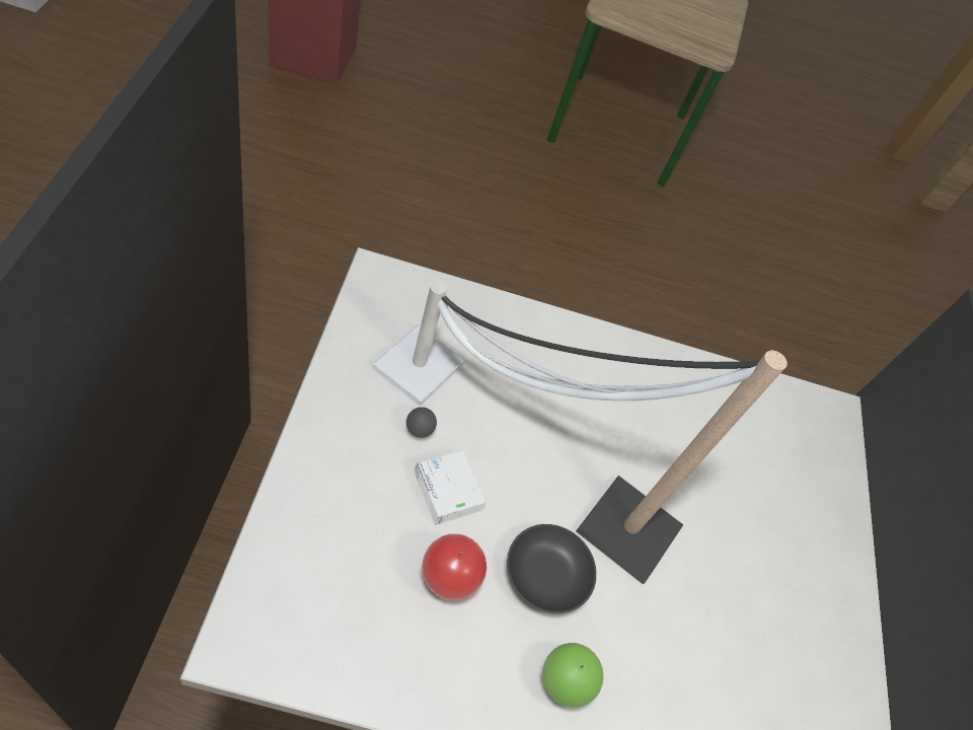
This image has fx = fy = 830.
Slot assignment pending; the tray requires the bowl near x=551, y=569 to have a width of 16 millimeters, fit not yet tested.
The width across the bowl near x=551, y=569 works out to 119 millimeters.
